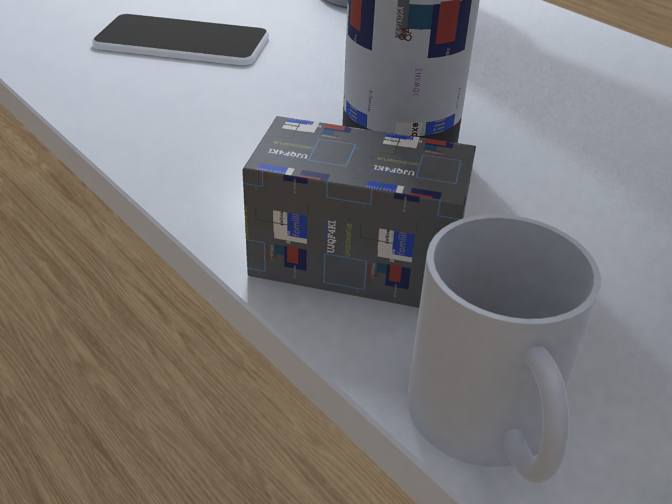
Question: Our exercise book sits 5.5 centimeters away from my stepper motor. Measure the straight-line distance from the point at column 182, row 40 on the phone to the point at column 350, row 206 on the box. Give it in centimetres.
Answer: ~38.3 centimeters

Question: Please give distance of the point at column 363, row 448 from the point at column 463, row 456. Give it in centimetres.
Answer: ~6 centimeters

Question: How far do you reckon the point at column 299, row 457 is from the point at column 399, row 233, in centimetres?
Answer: ~85.1 centimeters

